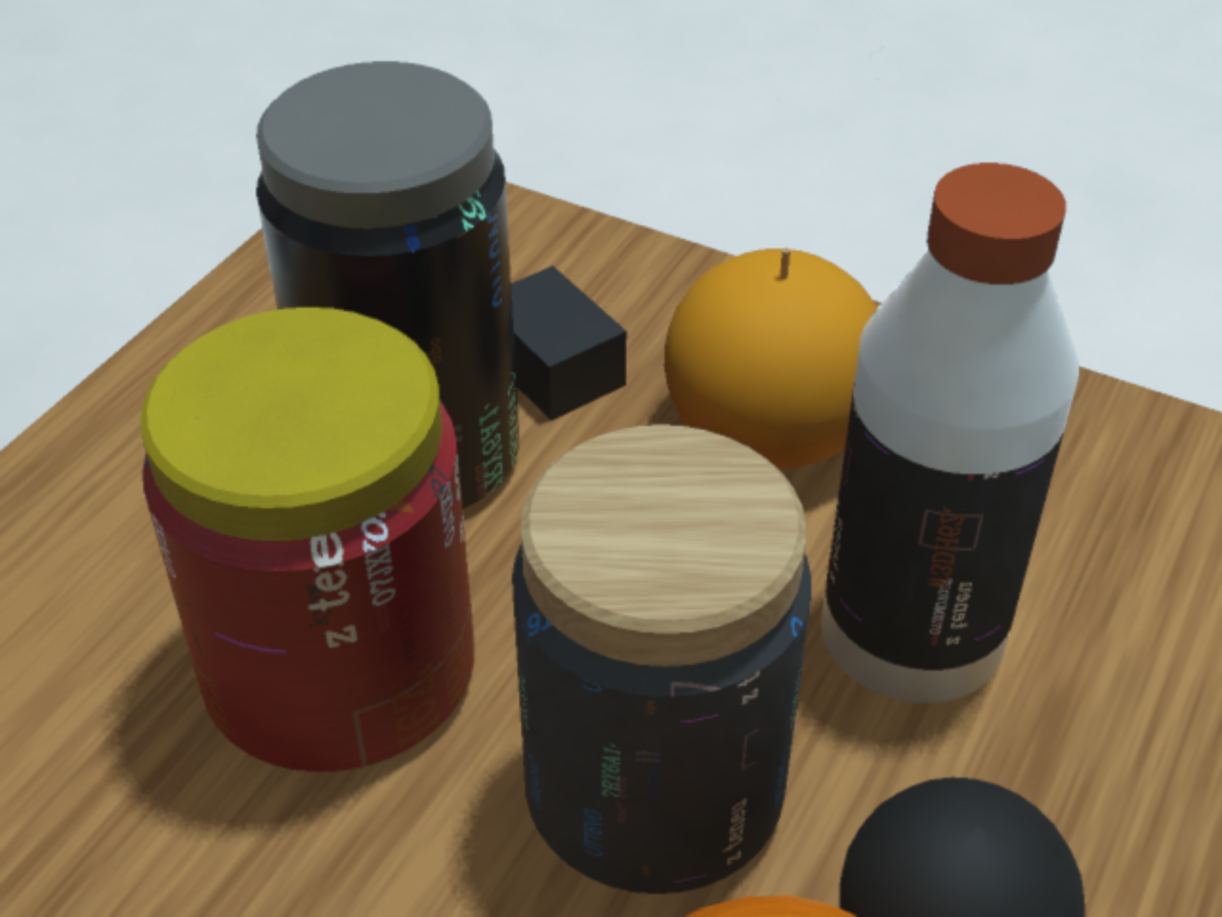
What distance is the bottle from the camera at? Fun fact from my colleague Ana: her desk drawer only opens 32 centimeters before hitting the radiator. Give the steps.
Actual size ≈ 5.3 cm
Edge pixels: (849, 405), (1057, 457)
Size in the image = √((1057 − 849)² + (457 − 405)²) = 214 px
Focal length ≈ 1620 px
Distance from the camera = focal length × actual size ÷ size in the image = 1620 × 5.3 ÷ 214 = 40.1 cm
